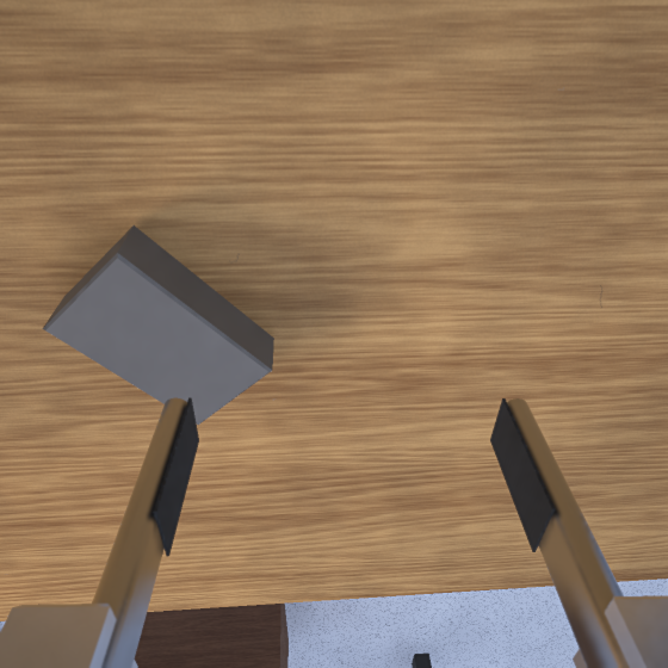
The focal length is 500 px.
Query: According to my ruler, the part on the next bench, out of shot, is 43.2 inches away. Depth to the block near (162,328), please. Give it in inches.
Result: 6.8 inches
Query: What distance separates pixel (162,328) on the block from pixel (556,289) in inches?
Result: 6 inches
